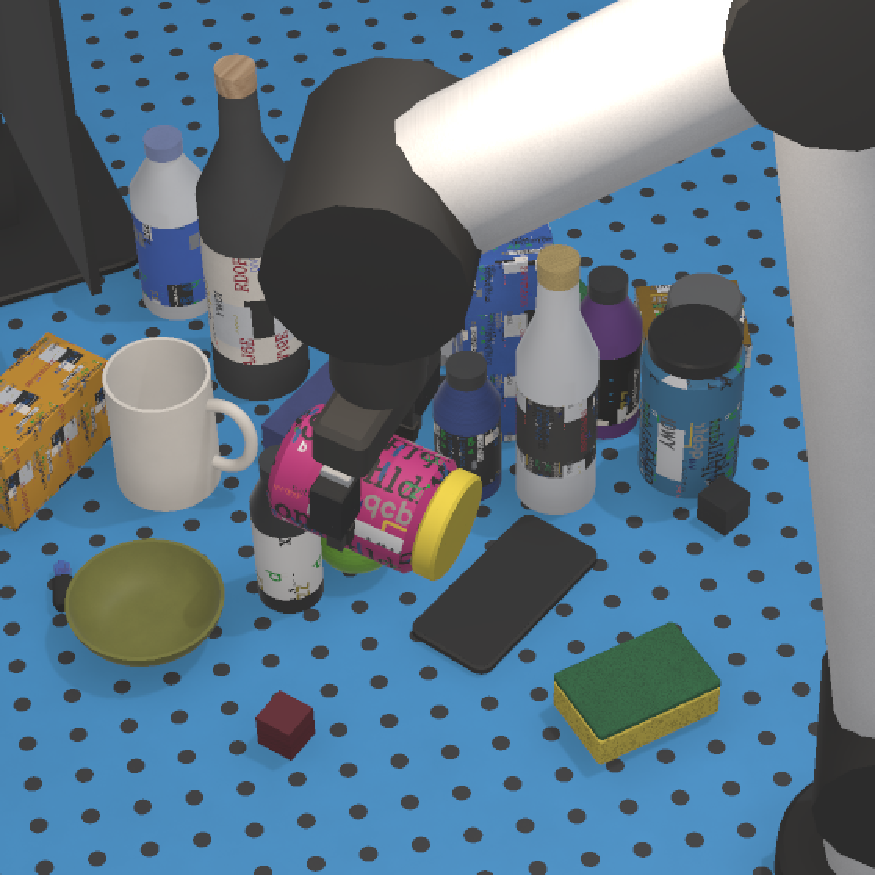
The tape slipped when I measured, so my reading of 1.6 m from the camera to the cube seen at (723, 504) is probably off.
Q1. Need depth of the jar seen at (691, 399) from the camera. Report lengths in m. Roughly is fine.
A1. 2 m

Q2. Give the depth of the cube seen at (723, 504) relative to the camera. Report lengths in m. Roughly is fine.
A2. 2 m

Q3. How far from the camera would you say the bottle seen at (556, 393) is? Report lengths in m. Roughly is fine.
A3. 1.9 m

